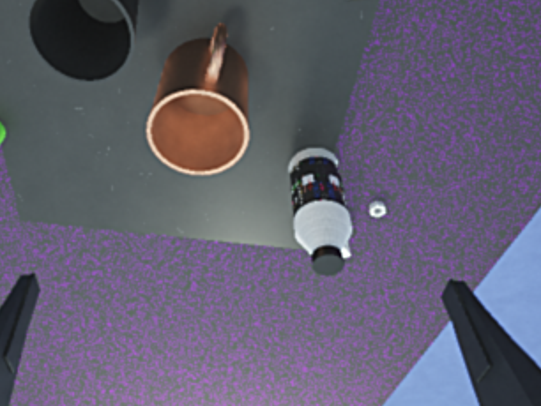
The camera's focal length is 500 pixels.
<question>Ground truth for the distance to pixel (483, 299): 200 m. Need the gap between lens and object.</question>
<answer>It looks closer to 201.4 centimeters, so I'd double-check that 200 m.</answer>
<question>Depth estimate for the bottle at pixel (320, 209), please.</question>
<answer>50.4 centimeters</answer>
